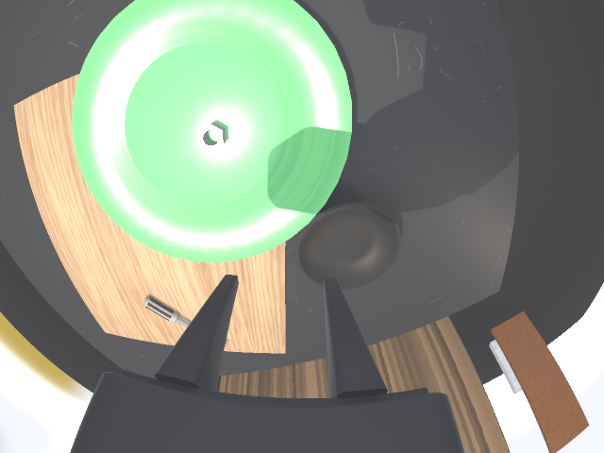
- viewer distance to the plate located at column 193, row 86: 6.4 inches
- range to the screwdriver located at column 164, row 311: 11 inches
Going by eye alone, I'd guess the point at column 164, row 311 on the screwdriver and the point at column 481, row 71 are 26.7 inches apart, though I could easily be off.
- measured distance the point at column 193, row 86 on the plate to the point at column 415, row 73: 6.9 inches
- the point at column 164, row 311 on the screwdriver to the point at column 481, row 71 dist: 17.3 inches
